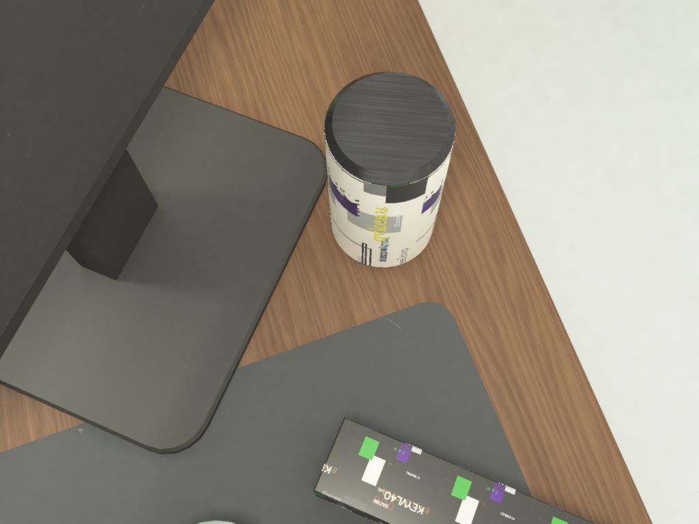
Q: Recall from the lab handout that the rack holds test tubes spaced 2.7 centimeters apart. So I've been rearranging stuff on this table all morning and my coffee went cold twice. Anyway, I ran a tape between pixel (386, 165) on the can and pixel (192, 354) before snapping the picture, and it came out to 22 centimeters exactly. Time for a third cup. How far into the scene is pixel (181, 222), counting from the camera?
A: The depth is 62.2 centimeters.
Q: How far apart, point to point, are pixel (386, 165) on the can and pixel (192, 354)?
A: 22 centimeters, as you mentioned.
